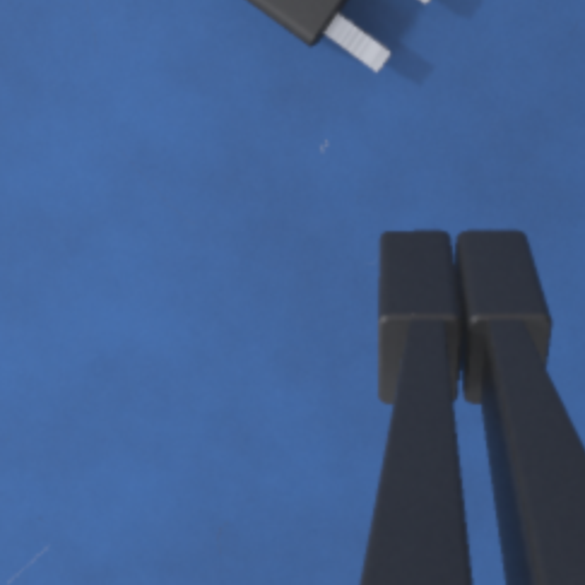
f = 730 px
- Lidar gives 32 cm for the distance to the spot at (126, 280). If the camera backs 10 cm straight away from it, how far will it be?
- That comes to 42 cm.
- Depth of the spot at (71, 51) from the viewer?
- 28.1 cm from the camera.
